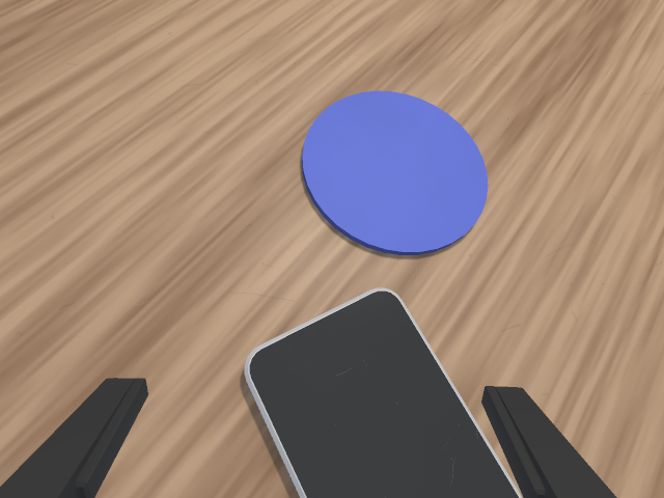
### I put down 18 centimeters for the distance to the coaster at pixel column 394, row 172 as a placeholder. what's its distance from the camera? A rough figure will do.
About 22 centimeters.

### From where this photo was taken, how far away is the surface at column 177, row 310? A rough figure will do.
About 18 centimeters.

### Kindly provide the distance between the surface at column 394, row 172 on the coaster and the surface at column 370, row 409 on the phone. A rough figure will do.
About 12 centimeters.

